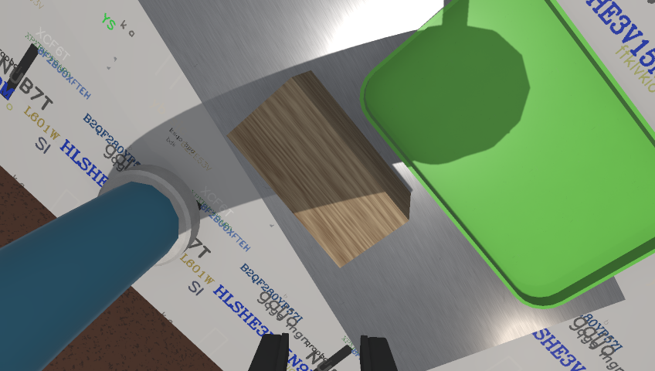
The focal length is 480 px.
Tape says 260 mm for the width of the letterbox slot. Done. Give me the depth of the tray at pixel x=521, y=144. Roughly 358 mm.
